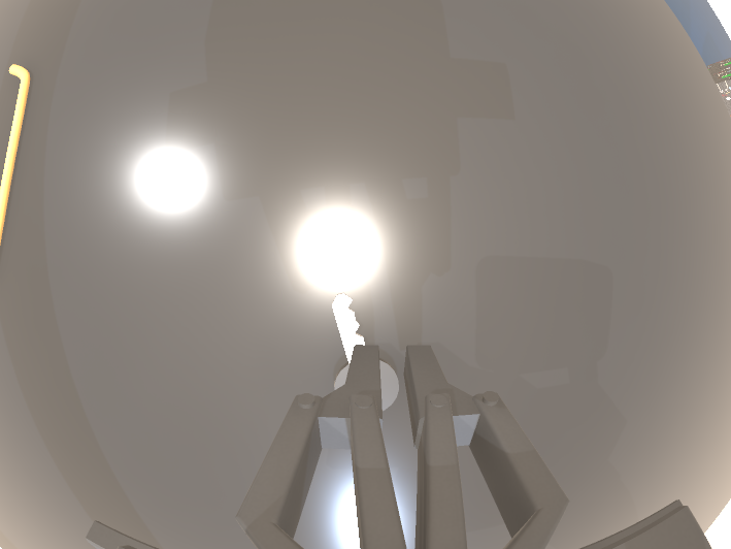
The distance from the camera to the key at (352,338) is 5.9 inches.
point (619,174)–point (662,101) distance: 4.4 inches
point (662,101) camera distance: 6.1 inches
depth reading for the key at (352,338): 5.9 inches
